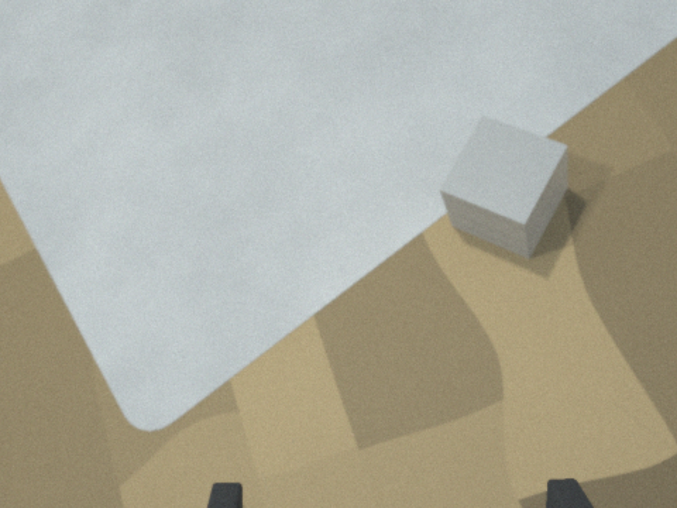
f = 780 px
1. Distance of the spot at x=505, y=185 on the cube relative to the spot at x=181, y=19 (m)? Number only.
0.215
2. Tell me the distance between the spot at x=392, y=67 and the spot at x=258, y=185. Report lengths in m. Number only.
0.084
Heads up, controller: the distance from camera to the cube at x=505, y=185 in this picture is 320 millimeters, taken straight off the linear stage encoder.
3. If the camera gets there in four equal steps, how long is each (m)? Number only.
0.08
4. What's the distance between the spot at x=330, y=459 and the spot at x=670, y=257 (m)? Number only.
0.167
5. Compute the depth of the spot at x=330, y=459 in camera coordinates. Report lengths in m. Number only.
0.337
